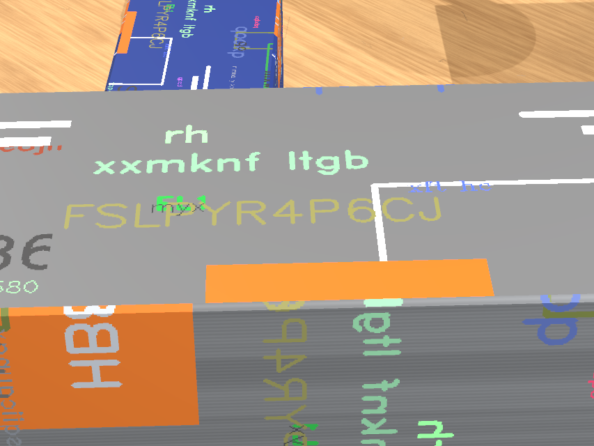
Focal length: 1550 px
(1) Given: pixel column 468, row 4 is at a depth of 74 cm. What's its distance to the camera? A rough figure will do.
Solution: 74 cm
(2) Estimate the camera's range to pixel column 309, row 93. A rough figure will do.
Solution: 25 cm
